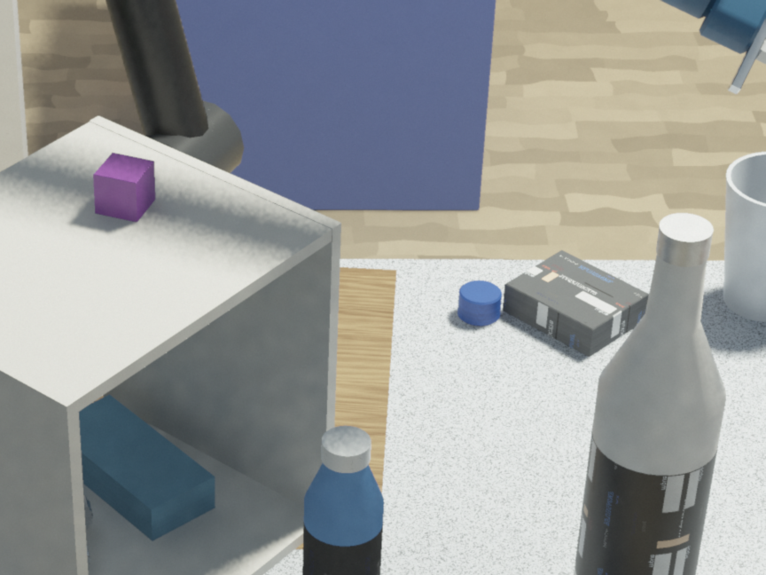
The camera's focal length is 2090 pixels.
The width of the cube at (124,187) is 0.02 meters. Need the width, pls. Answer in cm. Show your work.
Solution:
True span = 2.0 cm, as given
Answer: 2.0 cm
